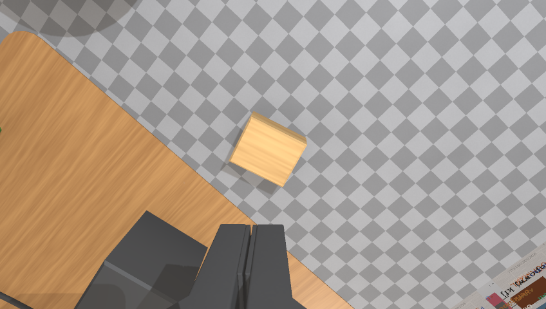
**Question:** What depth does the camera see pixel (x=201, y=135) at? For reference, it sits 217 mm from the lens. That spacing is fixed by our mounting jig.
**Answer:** 217 mm

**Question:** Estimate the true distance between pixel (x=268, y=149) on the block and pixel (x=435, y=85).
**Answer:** 104 mm

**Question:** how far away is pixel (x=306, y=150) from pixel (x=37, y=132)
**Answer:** 174 mm

